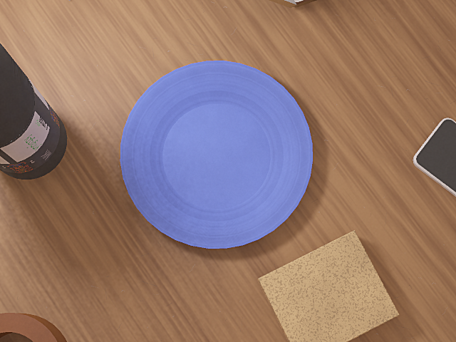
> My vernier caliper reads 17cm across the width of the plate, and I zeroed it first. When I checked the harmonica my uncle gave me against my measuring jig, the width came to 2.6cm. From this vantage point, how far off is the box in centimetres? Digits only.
66.4
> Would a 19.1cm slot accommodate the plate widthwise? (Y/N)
Y
